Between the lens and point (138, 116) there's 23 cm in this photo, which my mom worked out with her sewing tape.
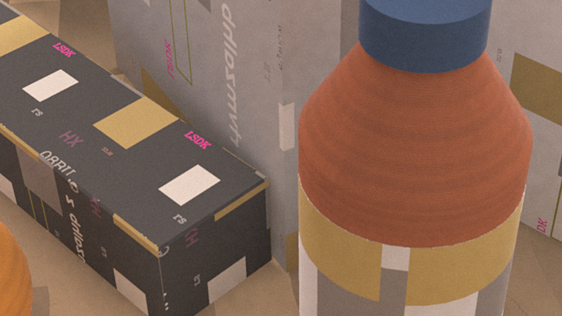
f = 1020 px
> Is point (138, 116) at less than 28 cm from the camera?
Yep.
